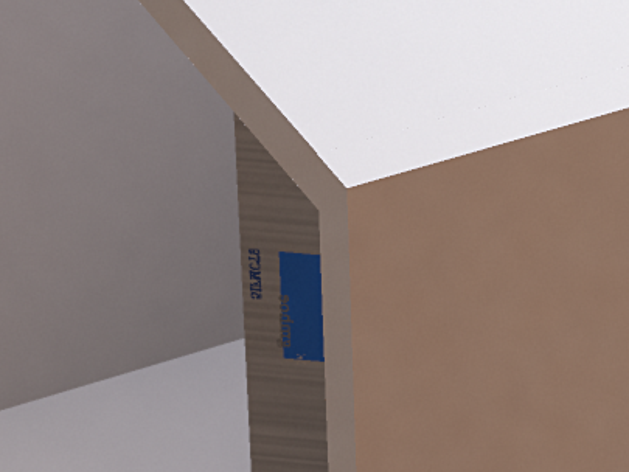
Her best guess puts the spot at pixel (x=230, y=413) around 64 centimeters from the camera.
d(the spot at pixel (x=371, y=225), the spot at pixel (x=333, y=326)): 3 centimeters.
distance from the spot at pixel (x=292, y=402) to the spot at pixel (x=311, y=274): 4 centimeters.
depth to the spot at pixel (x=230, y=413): 128 centimeters.
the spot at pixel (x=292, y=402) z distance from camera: 119 centimeters.
